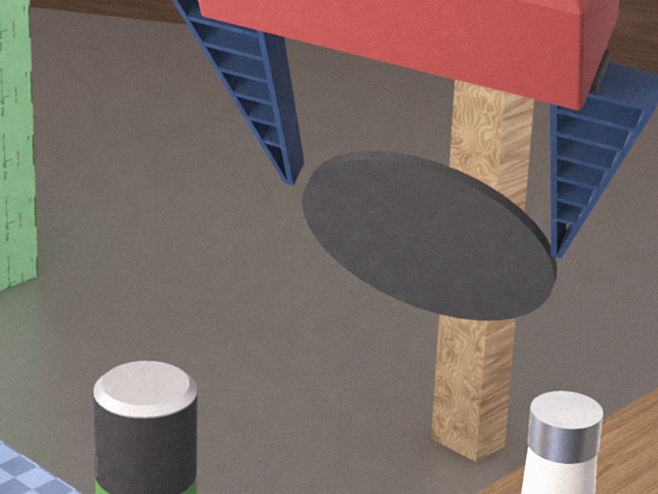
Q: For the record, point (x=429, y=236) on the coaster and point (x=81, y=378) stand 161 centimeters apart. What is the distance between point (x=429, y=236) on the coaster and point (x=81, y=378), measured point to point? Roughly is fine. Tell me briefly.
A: I get 161 centimeters.
